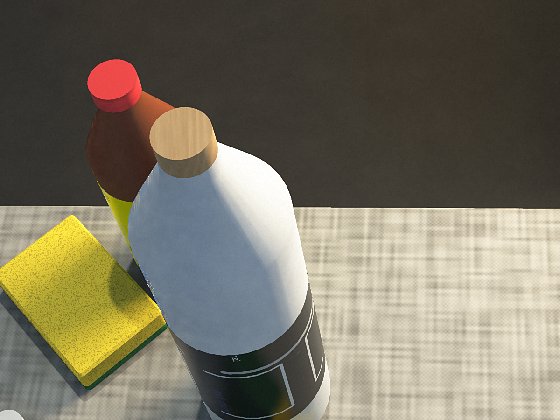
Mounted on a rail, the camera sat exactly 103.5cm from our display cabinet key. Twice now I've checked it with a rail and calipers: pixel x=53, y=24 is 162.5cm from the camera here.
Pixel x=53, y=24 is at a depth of 162.5cm.
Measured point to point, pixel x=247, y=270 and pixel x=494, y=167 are 99.7cm apart.
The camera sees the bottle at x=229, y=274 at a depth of 46cm.
